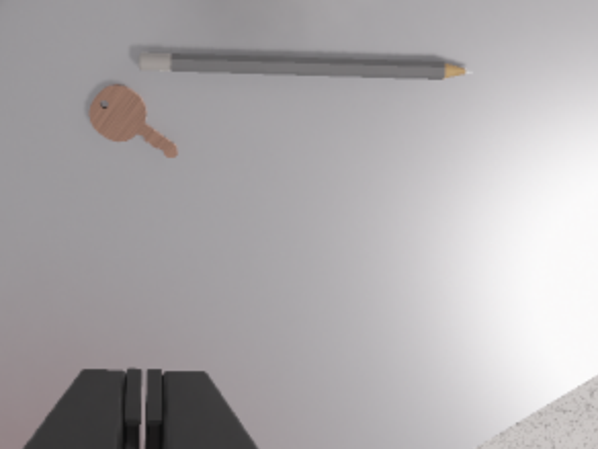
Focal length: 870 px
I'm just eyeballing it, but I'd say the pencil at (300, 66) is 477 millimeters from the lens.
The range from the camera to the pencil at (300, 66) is 388 millimeters.
